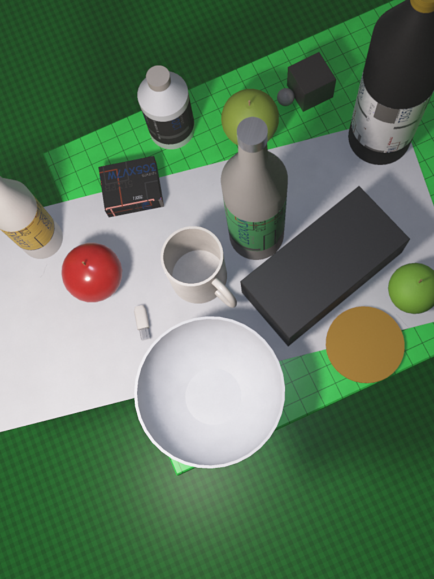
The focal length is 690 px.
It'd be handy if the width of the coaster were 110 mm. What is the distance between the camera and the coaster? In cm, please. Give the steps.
Actual span ≈ 10.2 cm
Edge pixels: (325, 344), (404, 344)
Apparent span = 404 - 325 = 79 px
Distance = focal length * actual span / apparent span = 690 * 10.2 / 79 = 89.1 cm
